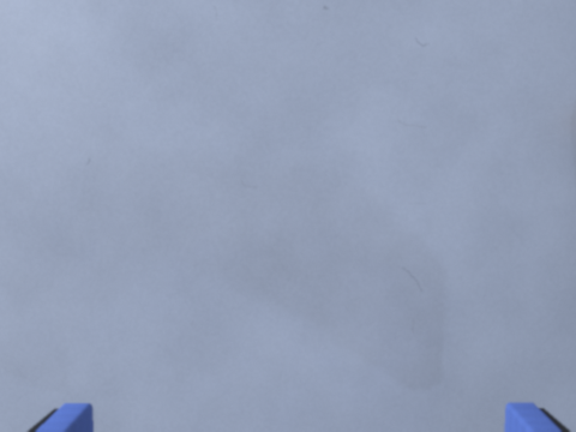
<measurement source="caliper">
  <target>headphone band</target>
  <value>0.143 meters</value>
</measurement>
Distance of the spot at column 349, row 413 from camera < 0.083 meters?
Nope
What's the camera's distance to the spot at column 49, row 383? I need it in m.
0.133 meters
